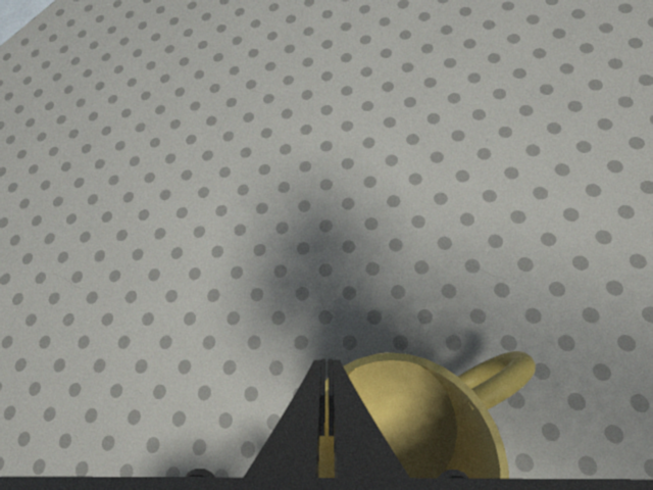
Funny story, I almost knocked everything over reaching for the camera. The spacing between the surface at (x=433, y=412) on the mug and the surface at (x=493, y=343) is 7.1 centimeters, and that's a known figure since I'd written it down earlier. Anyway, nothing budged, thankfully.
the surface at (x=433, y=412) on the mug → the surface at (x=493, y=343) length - 7.1 centimeters.
